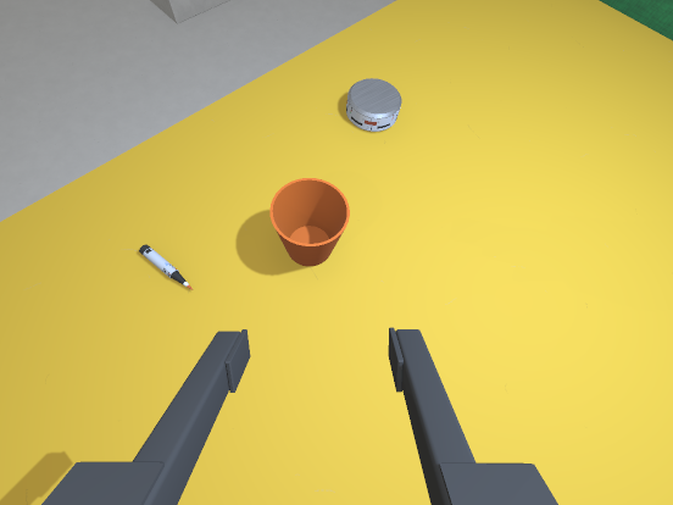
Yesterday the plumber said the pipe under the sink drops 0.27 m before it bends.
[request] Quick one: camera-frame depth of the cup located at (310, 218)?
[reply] 0.44 m
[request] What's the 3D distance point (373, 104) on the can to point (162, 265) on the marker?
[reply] 0.378 m
